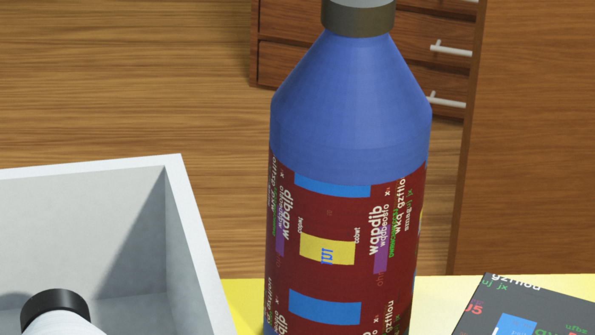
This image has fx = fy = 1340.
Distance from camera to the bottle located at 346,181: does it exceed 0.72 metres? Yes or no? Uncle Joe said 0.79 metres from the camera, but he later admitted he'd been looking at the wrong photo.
no
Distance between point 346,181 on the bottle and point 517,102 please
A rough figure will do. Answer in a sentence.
In the real scene, point 346,181 on the bottle and point 517,102 are separated by 1.31 metres, point to point.
